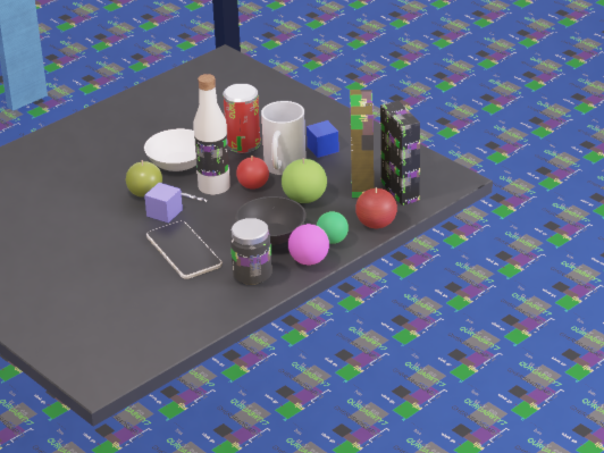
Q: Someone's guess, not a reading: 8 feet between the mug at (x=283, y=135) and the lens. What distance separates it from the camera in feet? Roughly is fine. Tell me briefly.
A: 10 feet or so.
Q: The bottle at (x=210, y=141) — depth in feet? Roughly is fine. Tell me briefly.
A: Close to 10 feet.
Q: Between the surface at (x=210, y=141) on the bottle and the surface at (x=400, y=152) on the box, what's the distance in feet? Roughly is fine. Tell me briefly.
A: Somewhere around 1 foot.
